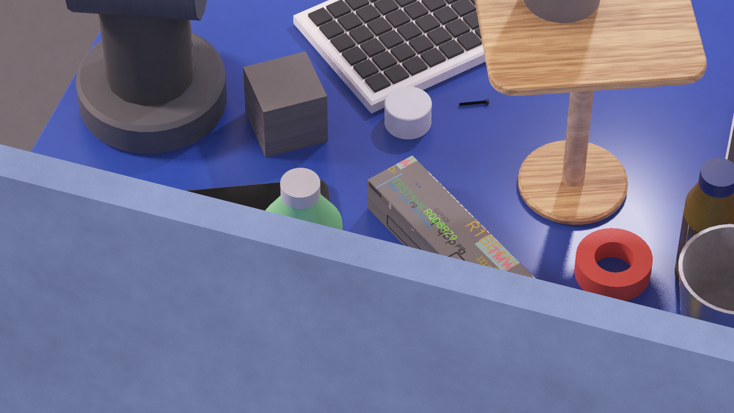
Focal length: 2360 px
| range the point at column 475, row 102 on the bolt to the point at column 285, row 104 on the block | 0.18 m |
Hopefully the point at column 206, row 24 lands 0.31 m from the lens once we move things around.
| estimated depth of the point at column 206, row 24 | 2.1 m |
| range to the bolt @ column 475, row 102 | 2.03 m |
